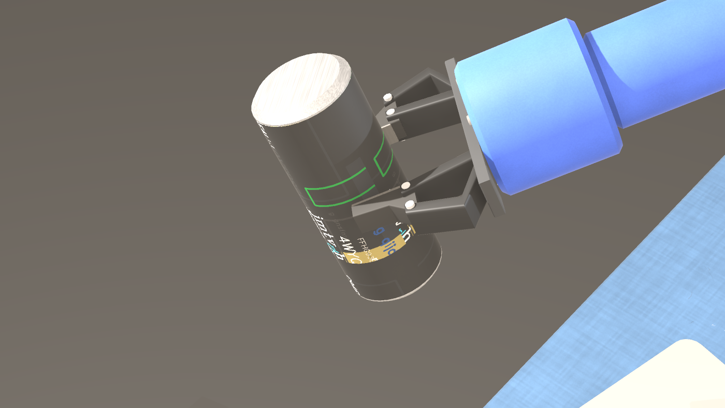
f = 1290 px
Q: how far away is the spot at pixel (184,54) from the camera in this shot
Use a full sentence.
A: The z-distance from the camera to the spot at pixel (184,54) is 2236 millimeters.
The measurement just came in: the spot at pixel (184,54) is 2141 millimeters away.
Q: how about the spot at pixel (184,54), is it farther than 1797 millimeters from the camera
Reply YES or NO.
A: YES
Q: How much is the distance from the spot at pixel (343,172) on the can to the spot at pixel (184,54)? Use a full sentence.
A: In the real scene, the spot at pixel (343,172) on the can and the spot at pixel (184,54) are separated by 1582 millimeters, point to point.
